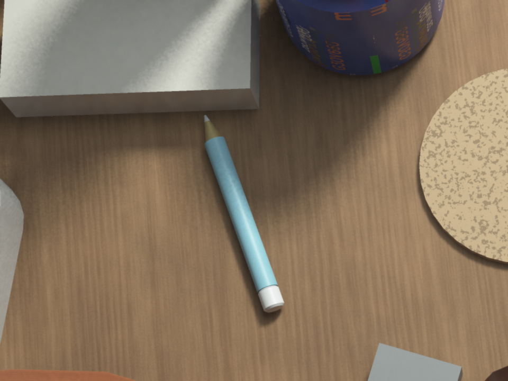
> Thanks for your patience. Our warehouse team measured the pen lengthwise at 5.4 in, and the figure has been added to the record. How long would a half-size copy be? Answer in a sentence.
Going by the figure you gave, it's 2.7 in.
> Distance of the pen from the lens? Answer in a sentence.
The camera sees the pen at a depth of 42.2 in.
